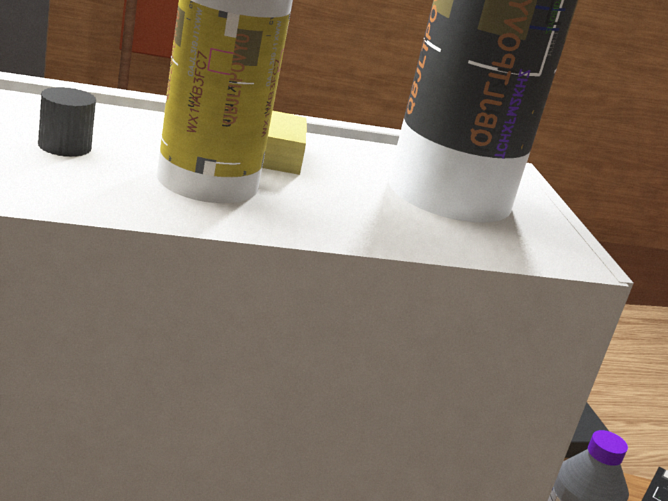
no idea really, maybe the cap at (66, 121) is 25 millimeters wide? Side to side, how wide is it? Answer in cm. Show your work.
Depth ≈ 50.1 cm
Edge pixels: (39, 119), (93, 124)
Size in pixels = sqrt((93 - 39)^2 + (124 - 119)^2) = 54 px
Focal length ≈ 940 px
Real size = depth * size in pixels / focal length = 50.1 * 54 / 940 = 2.9 cm
